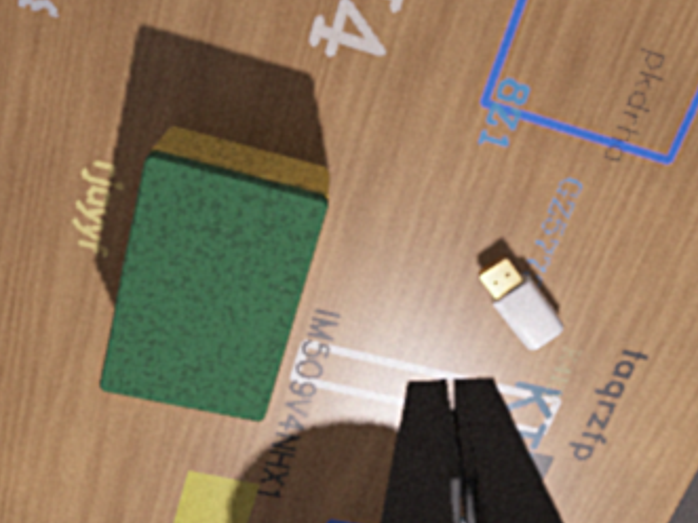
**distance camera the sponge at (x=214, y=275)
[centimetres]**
roughly 23.6 centimetres

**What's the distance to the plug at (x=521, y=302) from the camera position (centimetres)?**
roughly 27 centimetres

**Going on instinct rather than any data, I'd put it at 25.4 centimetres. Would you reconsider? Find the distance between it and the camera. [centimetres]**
roughly 27 centimetres

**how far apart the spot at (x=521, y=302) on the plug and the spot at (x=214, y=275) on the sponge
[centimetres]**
roughly 11.2 centimetres

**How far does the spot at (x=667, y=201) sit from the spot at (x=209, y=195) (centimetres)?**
roughly 16.4 centimetres

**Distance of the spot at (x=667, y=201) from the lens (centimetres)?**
roughly 26.3 centimetres

